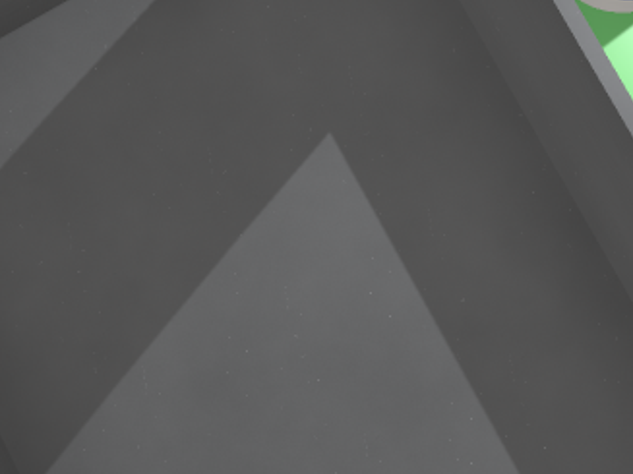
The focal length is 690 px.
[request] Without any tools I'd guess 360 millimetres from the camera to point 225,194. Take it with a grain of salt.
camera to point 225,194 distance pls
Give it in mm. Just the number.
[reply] 261
